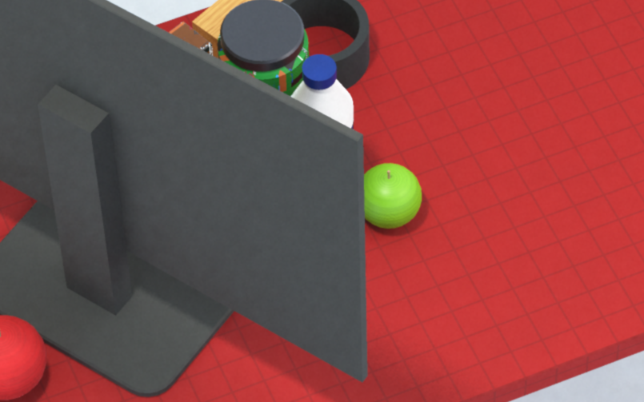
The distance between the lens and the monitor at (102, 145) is 2.5 m.
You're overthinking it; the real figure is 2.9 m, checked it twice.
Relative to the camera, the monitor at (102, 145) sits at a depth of 2.9 m.
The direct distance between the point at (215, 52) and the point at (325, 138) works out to 0.6 m.
